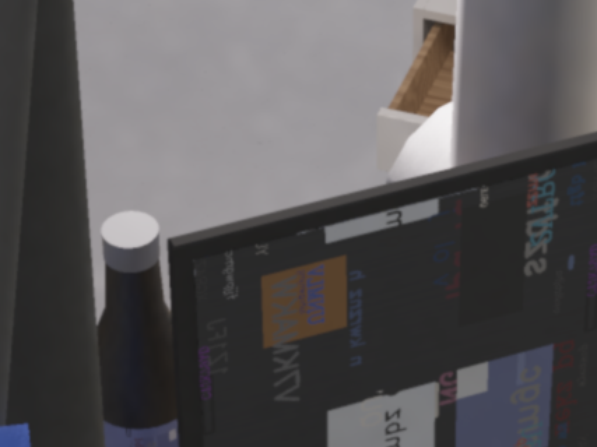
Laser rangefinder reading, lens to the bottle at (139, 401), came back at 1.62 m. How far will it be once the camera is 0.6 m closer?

1.02 m.

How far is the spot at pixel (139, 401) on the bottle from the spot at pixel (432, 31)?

1.43 m.

